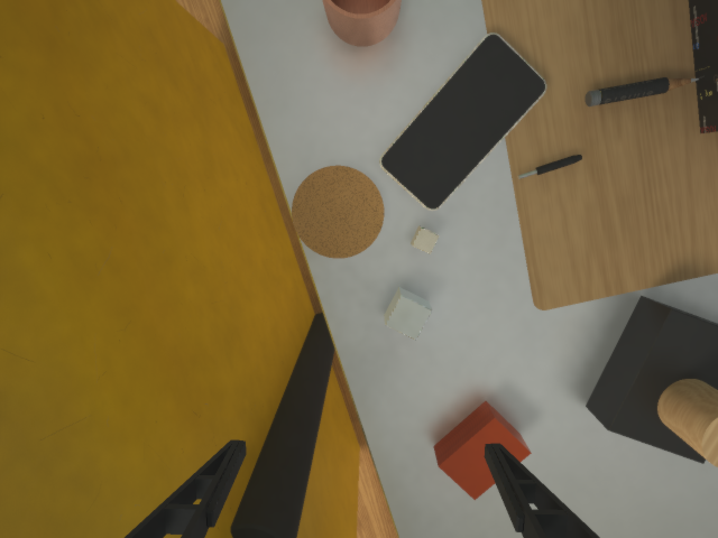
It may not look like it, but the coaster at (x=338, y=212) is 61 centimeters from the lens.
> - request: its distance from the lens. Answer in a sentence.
It's 61 centimeters away.
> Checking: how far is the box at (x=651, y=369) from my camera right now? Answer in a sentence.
The camera is 57.9 centimeters from the box at (x=651, y=369).
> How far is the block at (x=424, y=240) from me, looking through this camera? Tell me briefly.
Depth: 59.4 centimeters.
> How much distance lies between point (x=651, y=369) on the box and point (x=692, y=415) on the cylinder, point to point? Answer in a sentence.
It comes to 6.7 centimeters.
